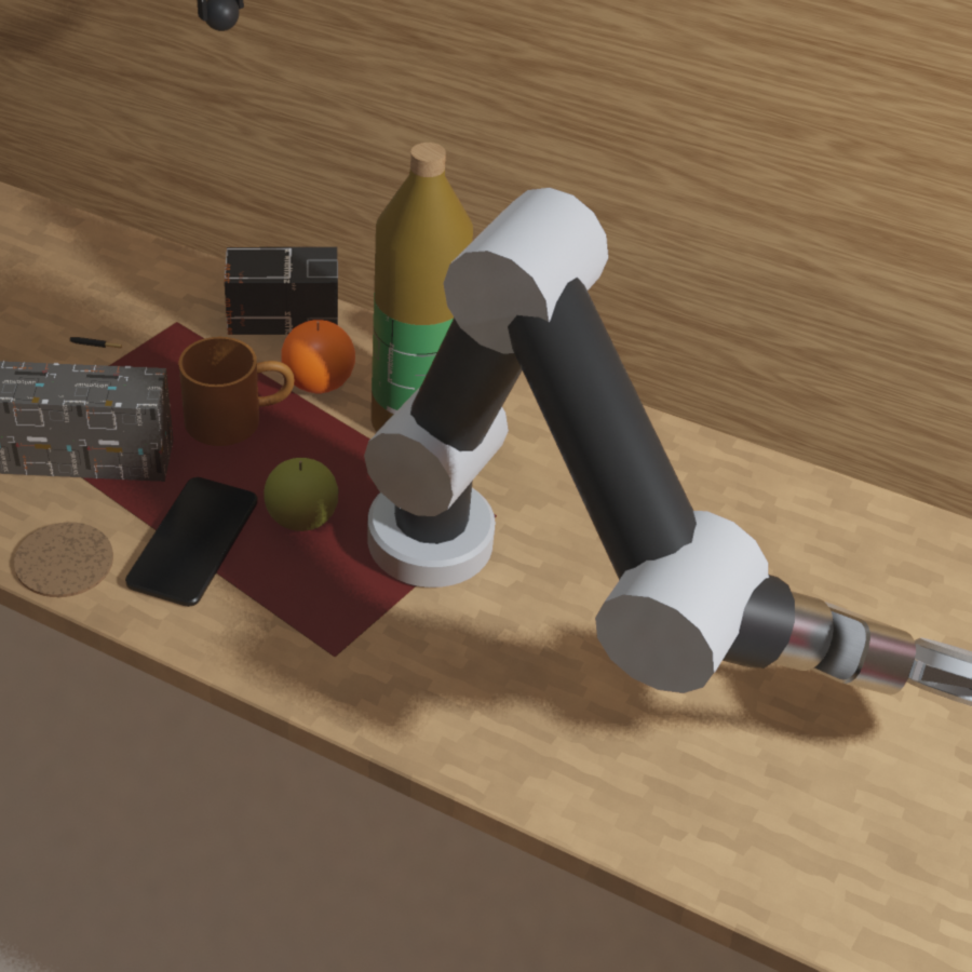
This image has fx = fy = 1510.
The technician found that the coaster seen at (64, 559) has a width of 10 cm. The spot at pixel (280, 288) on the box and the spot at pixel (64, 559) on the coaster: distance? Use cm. 43 cm
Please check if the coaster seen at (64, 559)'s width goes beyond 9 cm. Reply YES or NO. YES
